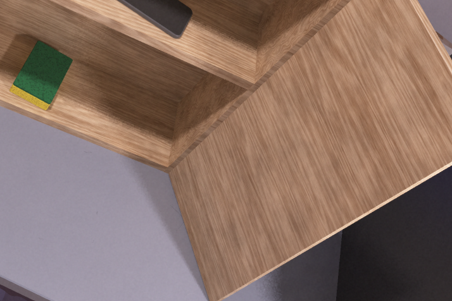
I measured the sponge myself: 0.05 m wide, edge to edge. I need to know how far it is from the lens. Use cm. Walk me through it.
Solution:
Physical span ~ 5.0 cm (your figure)
Edge pixels: (23, 65), (59, 85)
Span in the image = sqrt((59 - 23)**2 + (85 - 65)**2) = 41 px
Focal length ~ 690 px
Depth = focal length * physical span / span in the image = 690 * 5.0 / 41 = 84.1 cm
